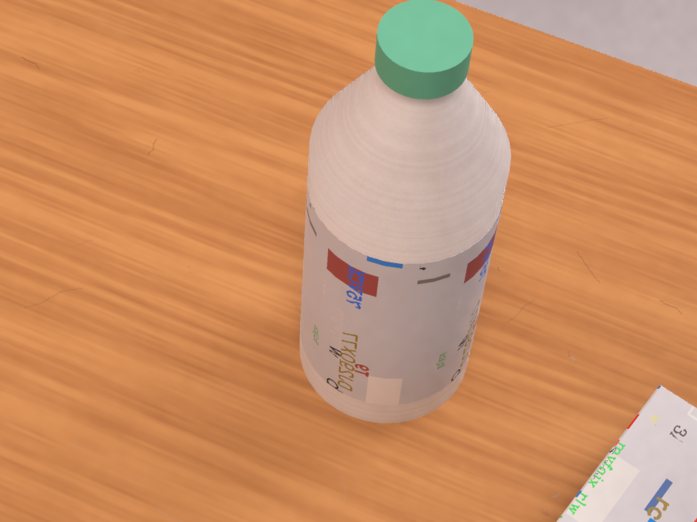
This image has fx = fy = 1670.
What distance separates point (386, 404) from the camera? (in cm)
Roughly 64.4 centimetres
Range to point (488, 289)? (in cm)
Roughly 69.4 centimetres
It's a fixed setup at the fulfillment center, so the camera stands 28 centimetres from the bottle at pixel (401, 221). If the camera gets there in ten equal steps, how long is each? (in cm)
2.8 centimetres
